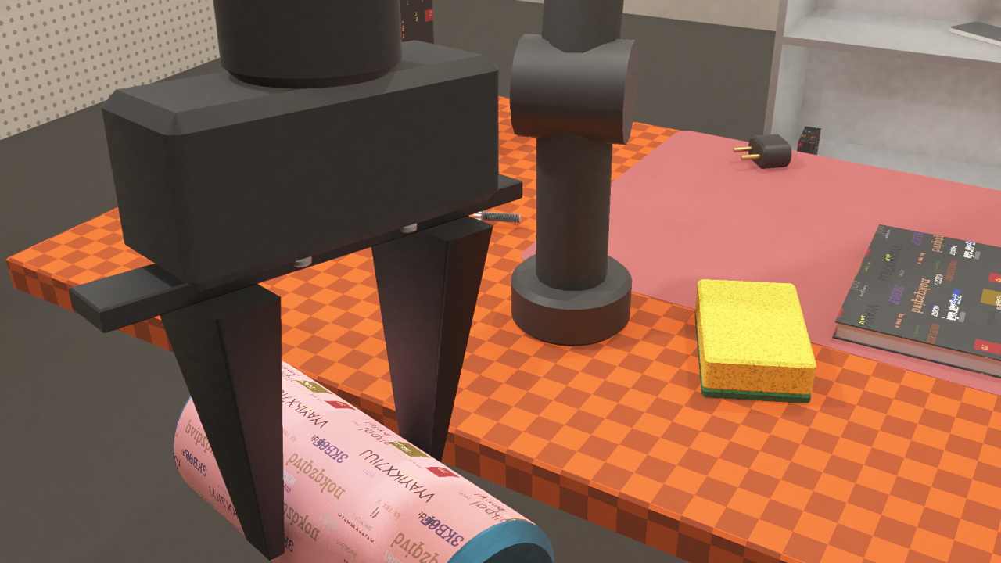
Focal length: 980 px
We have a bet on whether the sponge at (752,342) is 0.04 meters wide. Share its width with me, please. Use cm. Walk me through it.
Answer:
Distance from the camera: about 60.6 cm
Edges: (697, 338), (810, 344)
Apparent size = sqrt((810 - 697)^2 + (344 - 338)^2) = 113 px
True size = distance from the camera * apparent size / focal length = 60.6 * 113 / 980 = 7.0 cm
